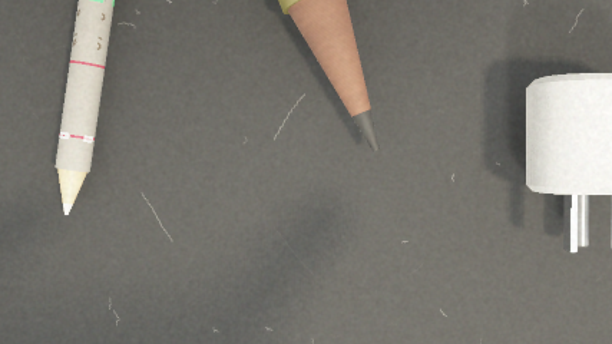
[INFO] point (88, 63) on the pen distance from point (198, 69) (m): 0.03
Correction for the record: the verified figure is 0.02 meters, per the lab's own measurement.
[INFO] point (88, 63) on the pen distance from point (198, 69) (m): 0.02
